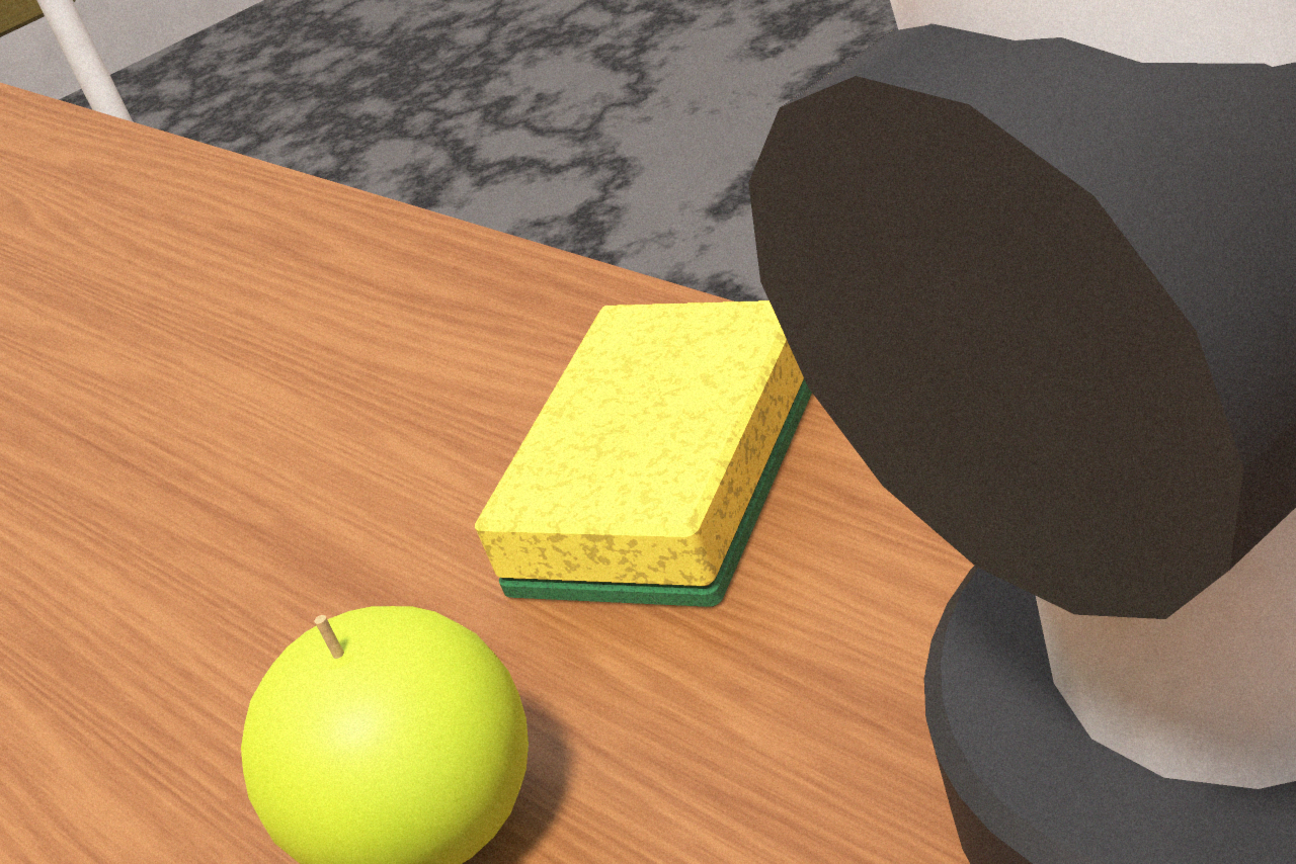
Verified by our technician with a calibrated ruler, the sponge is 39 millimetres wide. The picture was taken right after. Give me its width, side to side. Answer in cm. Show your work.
Physical size ≈ 3.9 cm (your figure)
Answer: 3.9 cm
